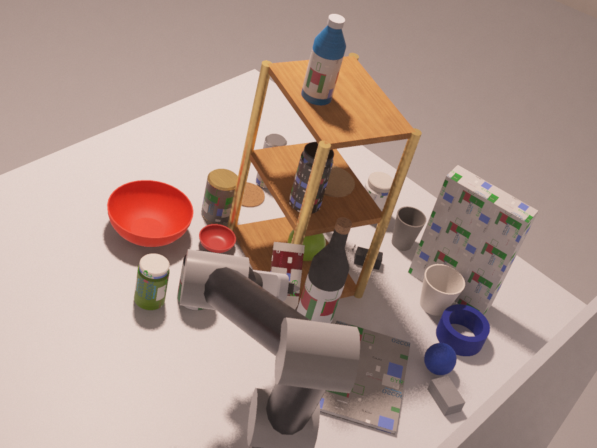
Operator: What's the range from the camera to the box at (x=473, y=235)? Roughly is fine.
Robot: 2 metres
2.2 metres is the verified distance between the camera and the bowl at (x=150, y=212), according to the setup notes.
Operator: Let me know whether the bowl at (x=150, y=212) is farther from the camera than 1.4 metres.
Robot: yes
